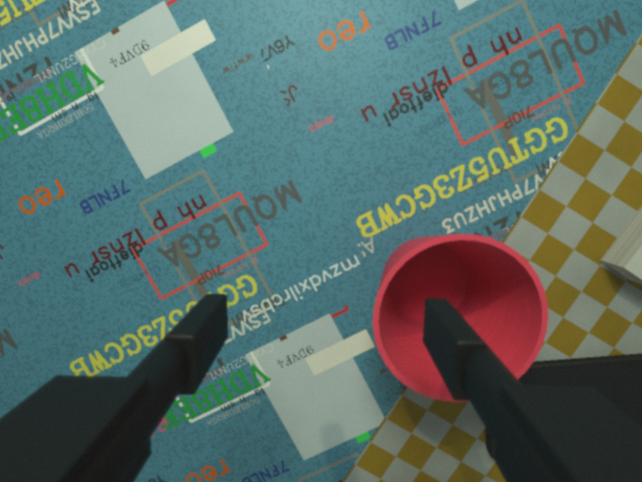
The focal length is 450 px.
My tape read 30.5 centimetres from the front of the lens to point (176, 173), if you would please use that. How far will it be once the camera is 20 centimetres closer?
10.5 centimetres

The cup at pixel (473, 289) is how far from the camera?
29.6 centimetres

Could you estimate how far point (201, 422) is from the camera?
33.1 centimetres

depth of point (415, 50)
28.8 centimetres

